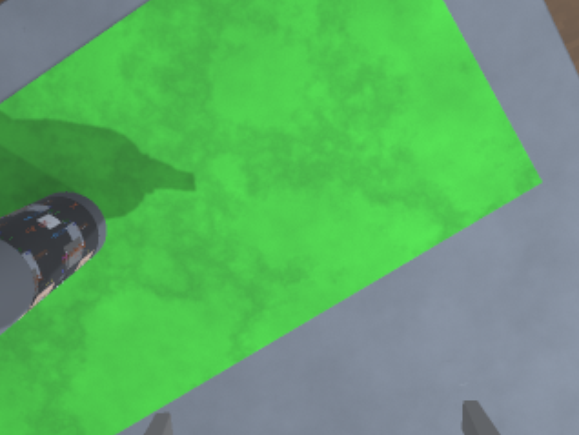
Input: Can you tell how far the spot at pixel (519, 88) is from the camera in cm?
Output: 35 cm
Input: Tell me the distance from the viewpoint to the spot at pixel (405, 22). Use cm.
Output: 33.8 cm
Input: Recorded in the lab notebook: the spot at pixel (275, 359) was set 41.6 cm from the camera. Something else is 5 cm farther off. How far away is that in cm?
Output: 46.6 cm
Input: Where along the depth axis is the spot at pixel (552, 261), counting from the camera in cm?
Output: 38.5 cm
